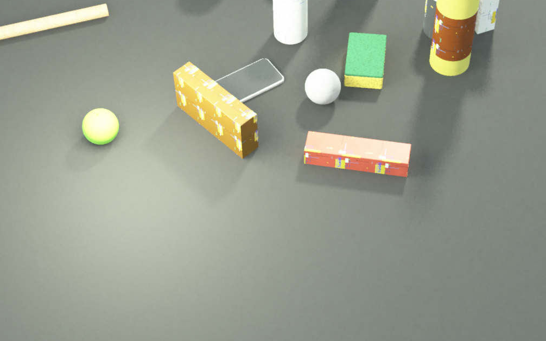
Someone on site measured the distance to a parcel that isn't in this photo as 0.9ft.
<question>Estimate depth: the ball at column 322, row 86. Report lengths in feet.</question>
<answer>Its depth is about 6.9ft.</answer>
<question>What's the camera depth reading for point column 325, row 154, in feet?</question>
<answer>Approximately 6.7ft.</answer>
